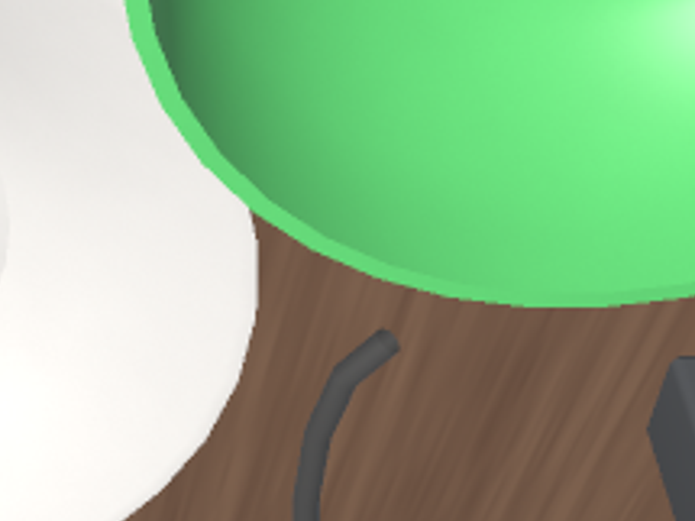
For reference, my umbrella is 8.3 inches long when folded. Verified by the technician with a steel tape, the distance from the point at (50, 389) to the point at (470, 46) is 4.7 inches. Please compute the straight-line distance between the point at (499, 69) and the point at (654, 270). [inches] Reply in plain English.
The straight-line distance between the point at (499, 69) and the point at (654, 270) is 1.7 inches.
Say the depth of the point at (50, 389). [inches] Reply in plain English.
Relative to the camera, the point at (50, 389) sits at a depth of 13.7 inches.
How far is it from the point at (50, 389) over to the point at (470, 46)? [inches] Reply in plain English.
Measured in 3D, the distance from the point at (50, 389) to the point at (470, 46) is 4.7 inches.
